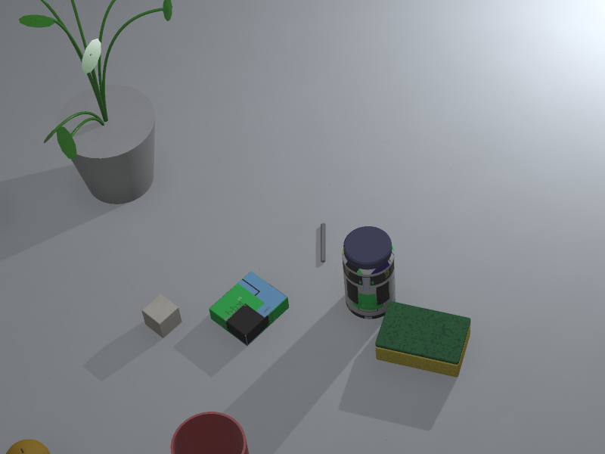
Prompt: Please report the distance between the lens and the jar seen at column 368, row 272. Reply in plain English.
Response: Roughly 1.85 m from the viewpoint.

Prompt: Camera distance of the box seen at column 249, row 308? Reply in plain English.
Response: 1.93 m.

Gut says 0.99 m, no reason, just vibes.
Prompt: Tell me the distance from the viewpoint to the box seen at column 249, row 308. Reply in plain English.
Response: Around 1.93 m.

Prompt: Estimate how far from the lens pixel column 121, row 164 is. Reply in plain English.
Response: 2.01 m.

